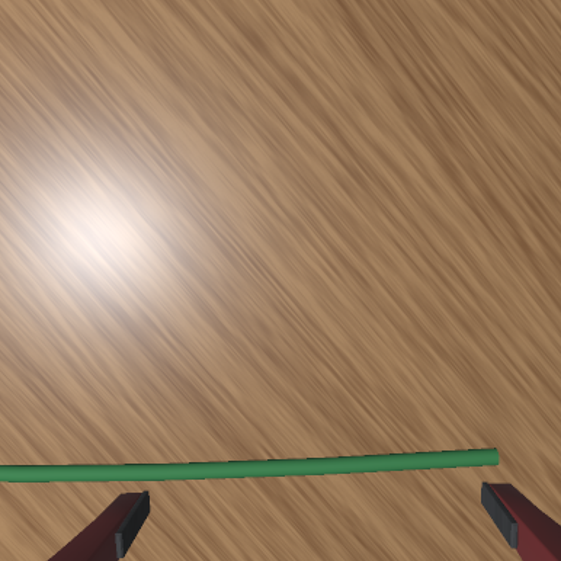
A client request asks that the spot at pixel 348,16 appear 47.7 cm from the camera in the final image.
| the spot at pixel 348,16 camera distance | 19.7 cm |
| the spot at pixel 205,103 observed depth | 20.1 cm |
